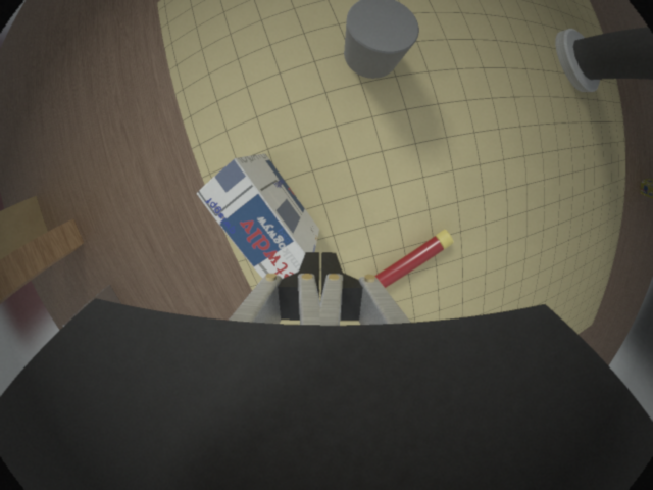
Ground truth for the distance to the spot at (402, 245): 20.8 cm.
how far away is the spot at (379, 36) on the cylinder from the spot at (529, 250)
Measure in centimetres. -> As the crow flies, the spot at (379, 36) on the cylinder to the spot at (529, 250) is 25.5 cm.
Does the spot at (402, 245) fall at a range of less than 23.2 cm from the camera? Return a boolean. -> true
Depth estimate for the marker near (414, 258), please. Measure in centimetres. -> The distance between the lens and the marker near (414, 258) is 19.8 cm.
